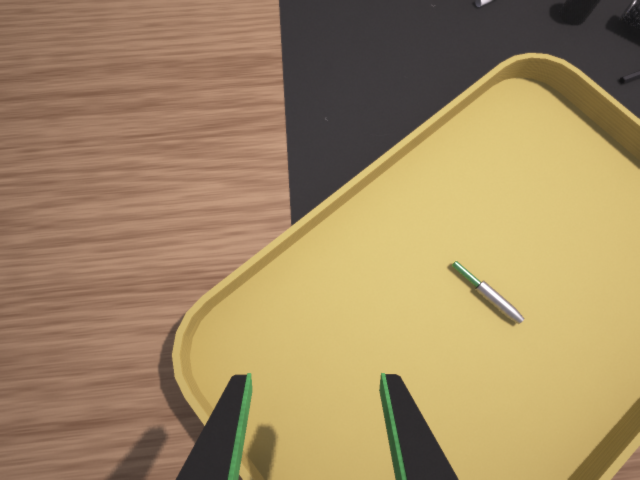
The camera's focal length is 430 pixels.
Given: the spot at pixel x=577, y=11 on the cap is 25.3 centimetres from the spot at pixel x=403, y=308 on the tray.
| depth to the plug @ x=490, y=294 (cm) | 24.6 |
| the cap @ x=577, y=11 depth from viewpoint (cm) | 30.9 |
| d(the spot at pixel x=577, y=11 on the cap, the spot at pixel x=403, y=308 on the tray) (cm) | 25.3 |
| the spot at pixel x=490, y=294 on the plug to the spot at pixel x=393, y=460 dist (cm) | 14.6 |
